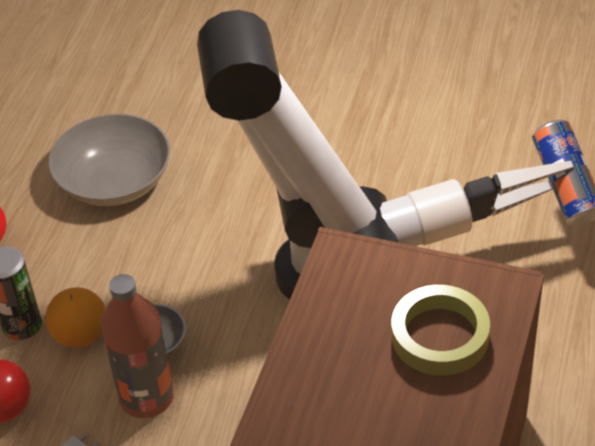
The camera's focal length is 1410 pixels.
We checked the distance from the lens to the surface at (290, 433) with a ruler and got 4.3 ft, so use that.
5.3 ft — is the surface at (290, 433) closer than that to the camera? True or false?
True

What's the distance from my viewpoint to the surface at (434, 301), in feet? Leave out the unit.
4.6

